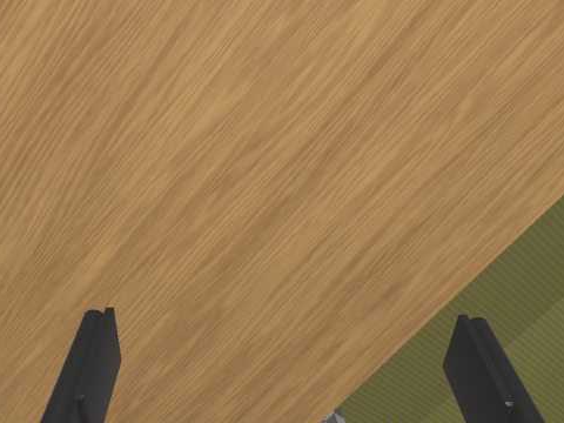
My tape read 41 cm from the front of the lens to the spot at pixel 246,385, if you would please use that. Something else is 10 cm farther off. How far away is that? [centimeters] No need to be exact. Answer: That would be 51 cm.
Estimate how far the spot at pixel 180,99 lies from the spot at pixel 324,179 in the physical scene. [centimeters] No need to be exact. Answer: 11 cm
